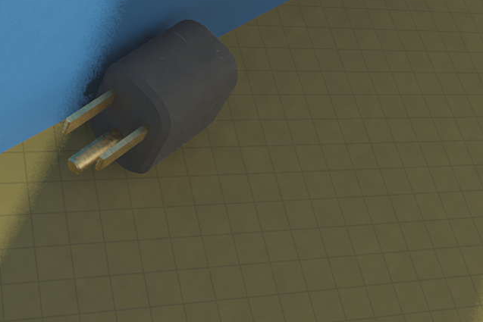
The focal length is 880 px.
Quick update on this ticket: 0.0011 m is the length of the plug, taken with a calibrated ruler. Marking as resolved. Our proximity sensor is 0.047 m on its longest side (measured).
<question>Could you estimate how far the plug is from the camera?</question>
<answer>0.217 m</answer>
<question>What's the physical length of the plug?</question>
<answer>It looks closer to 0.051 m, so I'd double-check that 0.0011 m.</answer>
